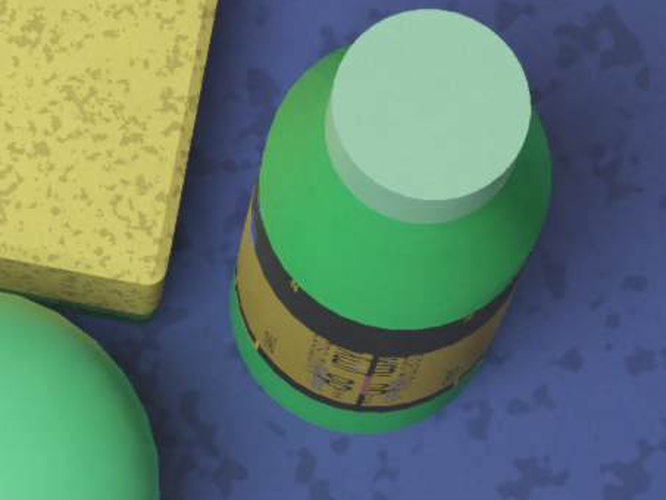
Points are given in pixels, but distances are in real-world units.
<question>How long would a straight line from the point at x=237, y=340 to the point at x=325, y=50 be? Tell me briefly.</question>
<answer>Around 0.055 metres.</answer>
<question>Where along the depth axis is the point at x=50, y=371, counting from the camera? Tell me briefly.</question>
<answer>Close to 0.873 metres.</answer>
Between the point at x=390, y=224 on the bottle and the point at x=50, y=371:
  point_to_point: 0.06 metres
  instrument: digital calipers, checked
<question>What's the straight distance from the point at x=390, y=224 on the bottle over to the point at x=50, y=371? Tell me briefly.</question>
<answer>It's 0.06 metres.</answer>
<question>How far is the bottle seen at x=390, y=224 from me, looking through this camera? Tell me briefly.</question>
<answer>Depth: 0.766 metres.</answer>
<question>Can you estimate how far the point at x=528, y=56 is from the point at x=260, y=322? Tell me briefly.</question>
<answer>Straight line: 0.073 metres.</answer>
